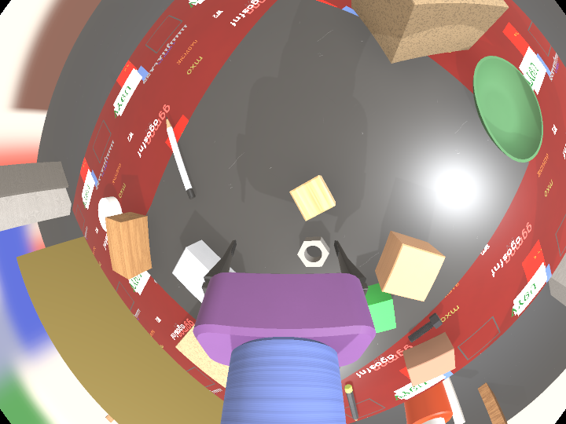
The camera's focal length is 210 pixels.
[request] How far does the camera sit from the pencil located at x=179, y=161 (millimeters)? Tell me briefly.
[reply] It's roughly 222 millimeters from the lens.
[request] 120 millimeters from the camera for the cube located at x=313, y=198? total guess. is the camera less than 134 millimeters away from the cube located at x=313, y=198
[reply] no
